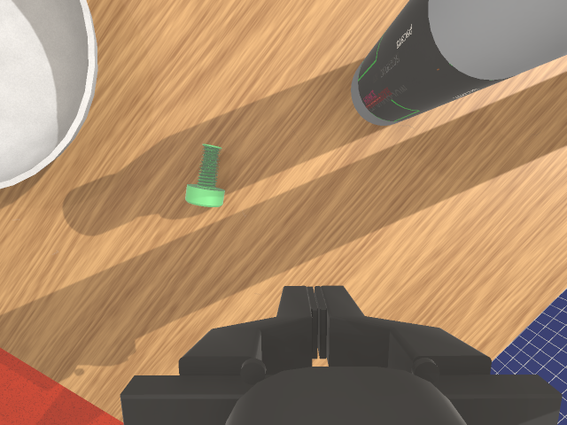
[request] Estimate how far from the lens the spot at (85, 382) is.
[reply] 0.192 metres.
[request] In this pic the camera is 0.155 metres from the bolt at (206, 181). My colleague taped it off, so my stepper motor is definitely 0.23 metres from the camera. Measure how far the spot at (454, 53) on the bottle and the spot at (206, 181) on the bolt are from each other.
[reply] 0.128 metres.
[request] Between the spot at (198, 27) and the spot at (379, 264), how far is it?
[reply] 0.193 metres.
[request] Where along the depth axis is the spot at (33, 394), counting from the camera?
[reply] 1.196 metres.
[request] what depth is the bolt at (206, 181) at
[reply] 0.155 metres.
